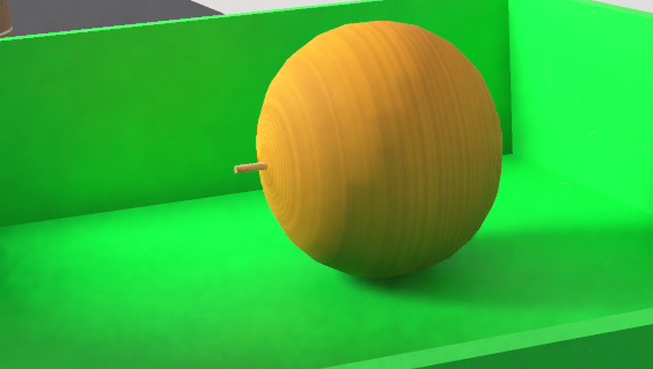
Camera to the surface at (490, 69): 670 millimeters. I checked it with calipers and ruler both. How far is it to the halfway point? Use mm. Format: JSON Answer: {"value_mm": 335}
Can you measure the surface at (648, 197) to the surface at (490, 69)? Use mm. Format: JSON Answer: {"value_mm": 118}
